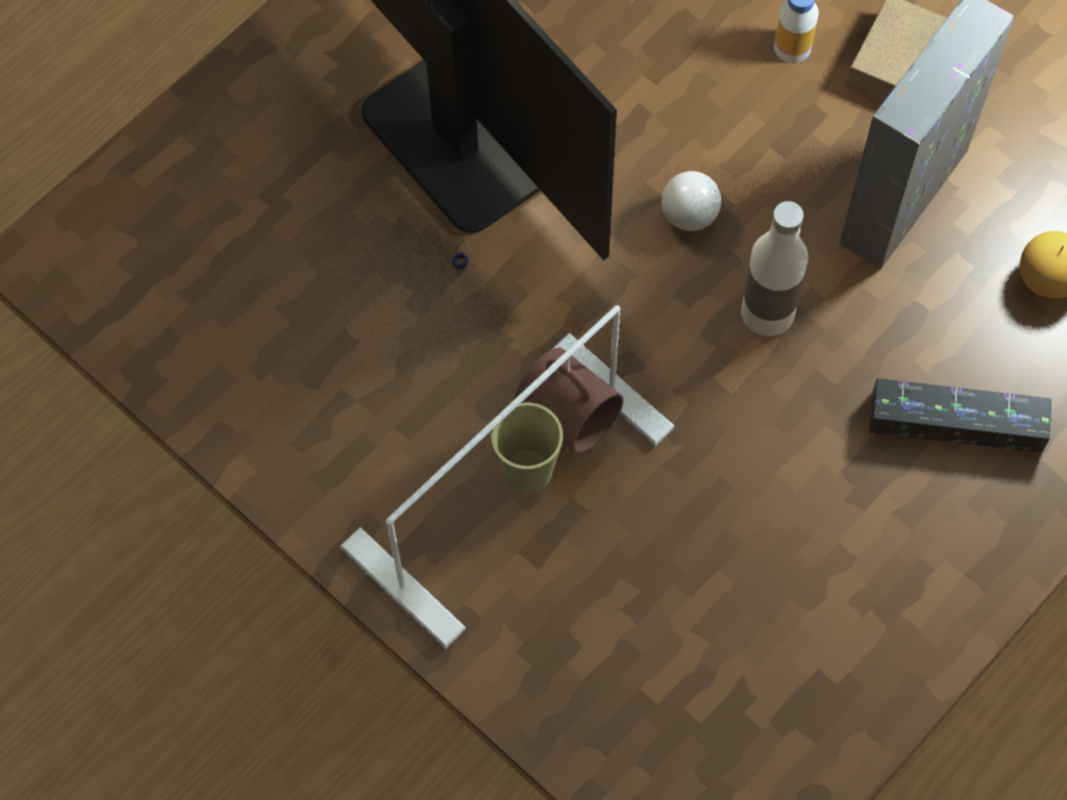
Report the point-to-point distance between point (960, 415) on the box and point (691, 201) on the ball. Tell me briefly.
1.2 ft or so.

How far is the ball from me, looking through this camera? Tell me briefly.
Around 8 ft.

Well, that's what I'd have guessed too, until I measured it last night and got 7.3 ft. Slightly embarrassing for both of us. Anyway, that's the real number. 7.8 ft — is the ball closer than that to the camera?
Yep.

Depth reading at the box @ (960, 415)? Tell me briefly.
That's 7.1 ft.

